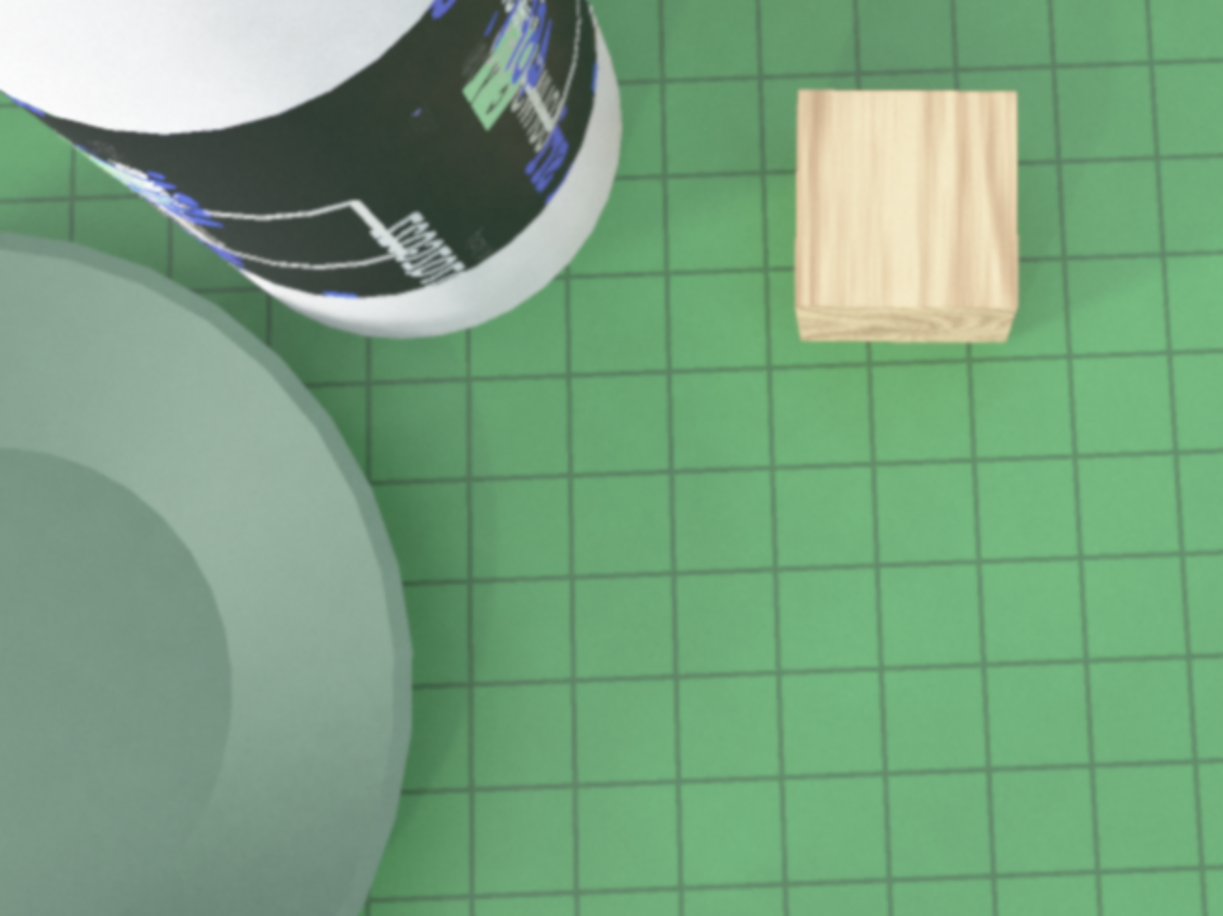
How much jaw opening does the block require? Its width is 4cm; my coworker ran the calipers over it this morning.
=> 4cm.
